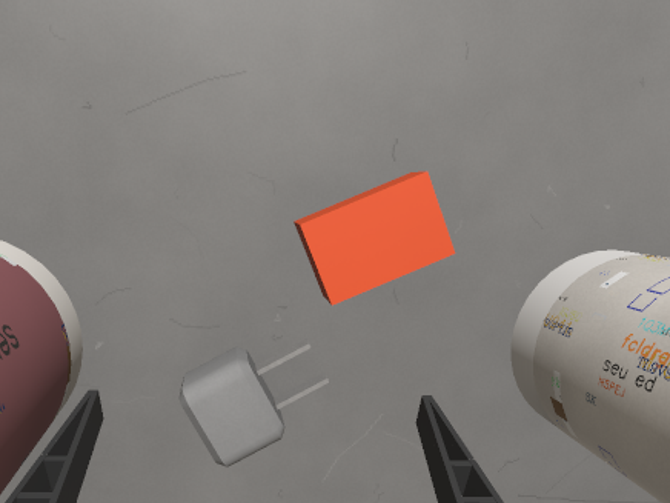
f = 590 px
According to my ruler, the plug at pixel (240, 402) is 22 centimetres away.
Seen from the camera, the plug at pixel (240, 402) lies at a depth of 22 centimetres.
